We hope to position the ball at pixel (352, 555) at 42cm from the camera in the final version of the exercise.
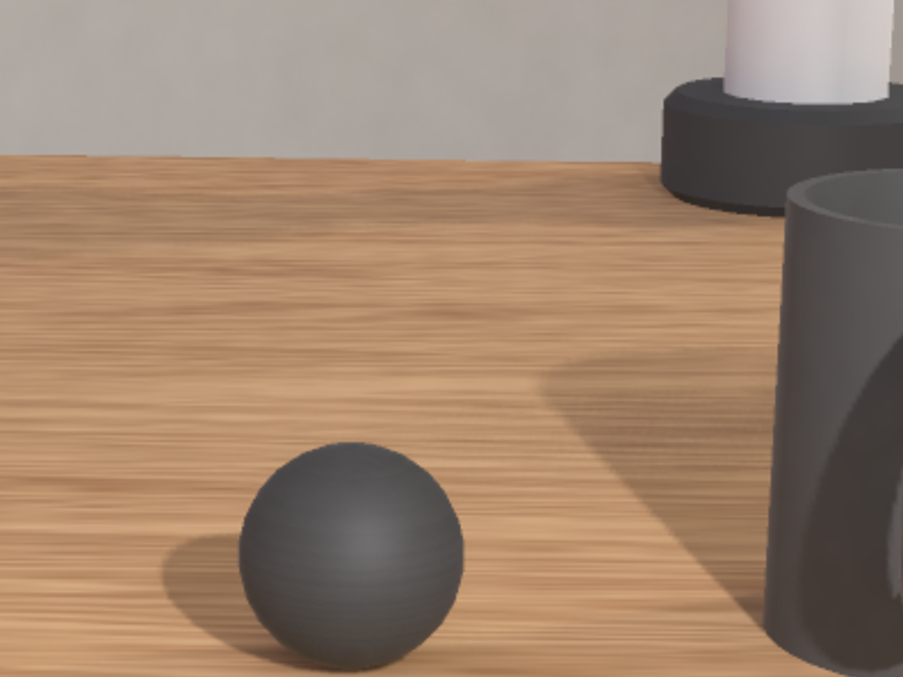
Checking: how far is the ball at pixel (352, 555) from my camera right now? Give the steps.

Physical size ≈ 3.9 cm
Opposite edges: (271, 475), (429, 633)
Size in pixels = √((429 − 271)² + (633 − 475)²) = 223 px
Focal length ≈ 2910 px
Depth = focal length × physical size / size in pixels = 2910 × 3.9 / 223 = 50.9 cm
